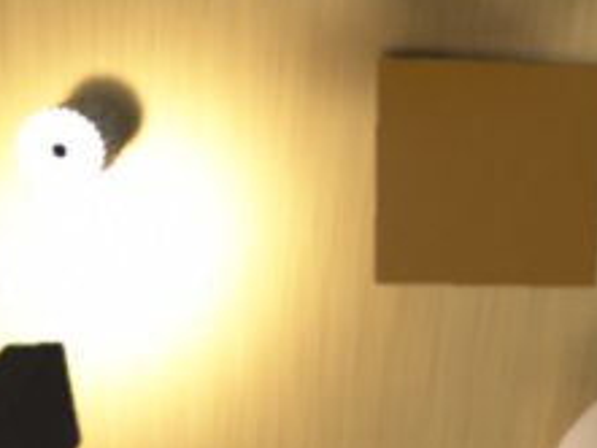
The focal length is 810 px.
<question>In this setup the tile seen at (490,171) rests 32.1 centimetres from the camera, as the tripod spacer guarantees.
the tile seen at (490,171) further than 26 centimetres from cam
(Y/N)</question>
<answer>Y.</answer>
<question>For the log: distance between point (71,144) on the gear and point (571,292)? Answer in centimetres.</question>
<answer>21 centimetres.</answer>
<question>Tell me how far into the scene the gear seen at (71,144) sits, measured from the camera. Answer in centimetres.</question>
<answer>32.4 centimetres.</answer>
